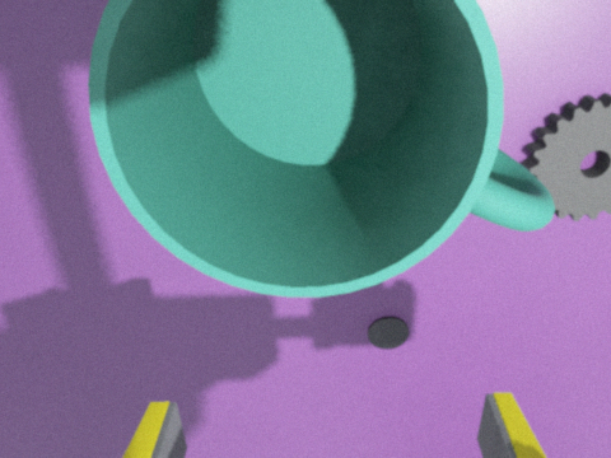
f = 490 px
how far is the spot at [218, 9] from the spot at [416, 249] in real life Approximately 10.1 centimetres.
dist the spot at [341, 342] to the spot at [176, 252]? Approximately 13.6 centimetres.
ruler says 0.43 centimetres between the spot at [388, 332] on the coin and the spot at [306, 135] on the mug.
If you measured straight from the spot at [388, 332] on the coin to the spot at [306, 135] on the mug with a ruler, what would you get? About 10.3 centimetres, going by the photo. Is 0.43 centimetres a typo?
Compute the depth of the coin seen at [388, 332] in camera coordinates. The camera is 22.5 centimetres from the coin seen at [388, 332].
